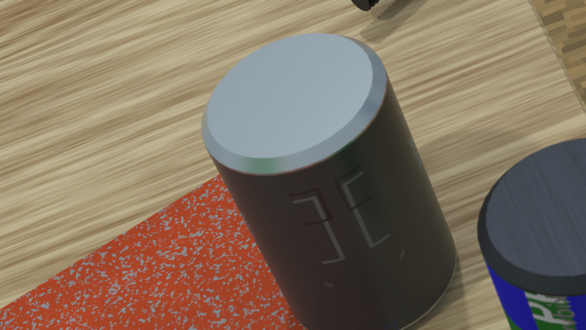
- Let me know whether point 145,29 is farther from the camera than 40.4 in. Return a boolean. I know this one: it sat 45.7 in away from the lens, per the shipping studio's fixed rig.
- True.
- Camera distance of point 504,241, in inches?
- 27.4 in.
